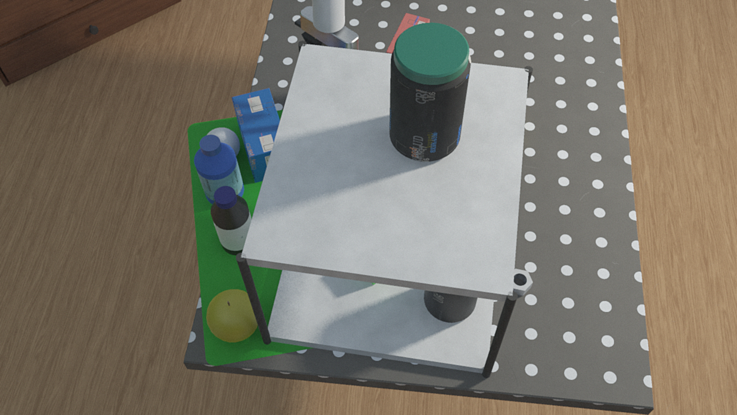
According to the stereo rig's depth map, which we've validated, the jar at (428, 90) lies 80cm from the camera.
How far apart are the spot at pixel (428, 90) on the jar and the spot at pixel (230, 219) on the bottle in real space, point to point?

approx. 37.3cm

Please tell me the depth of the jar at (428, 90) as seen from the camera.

80cm

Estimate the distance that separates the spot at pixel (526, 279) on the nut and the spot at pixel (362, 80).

approx. 36.2cm

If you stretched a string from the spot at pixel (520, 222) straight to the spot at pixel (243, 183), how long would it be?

approx. 42.5cm

